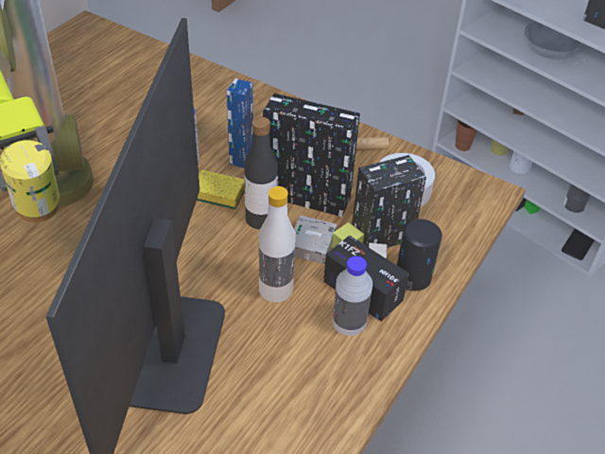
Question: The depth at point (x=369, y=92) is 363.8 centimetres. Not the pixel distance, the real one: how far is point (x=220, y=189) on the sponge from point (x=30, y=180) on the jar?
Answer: 62.9 centimetres

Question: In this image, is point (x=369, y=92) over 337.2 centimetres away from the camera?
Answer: yes

